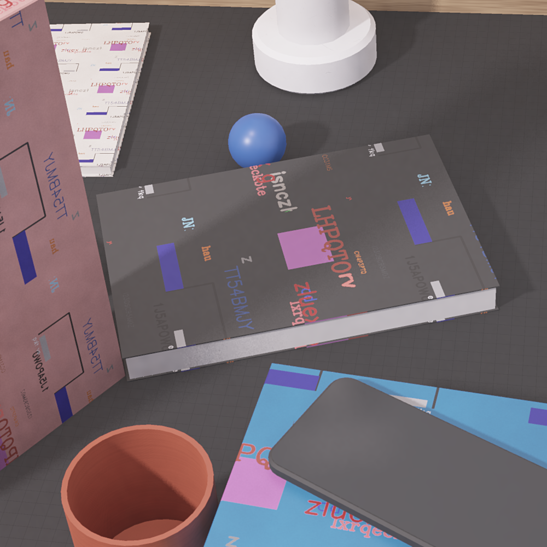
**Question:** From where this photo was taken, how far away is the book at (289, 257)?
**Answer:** approx. 94.8 centimeters

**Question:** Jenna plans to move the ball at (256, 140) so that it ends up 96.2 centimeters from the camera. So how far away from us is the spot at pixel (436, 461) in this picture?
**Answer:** approx. 71.6 centimeters

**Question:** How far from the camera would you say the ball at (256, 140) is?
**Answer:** approx. 102.3 centimeters

